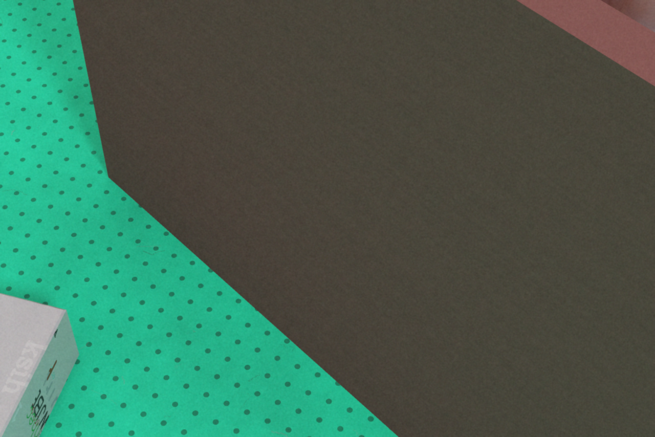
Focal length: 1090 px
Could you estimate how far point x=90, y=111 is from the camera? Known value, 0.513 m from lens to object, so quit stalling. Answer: 0.513 m.
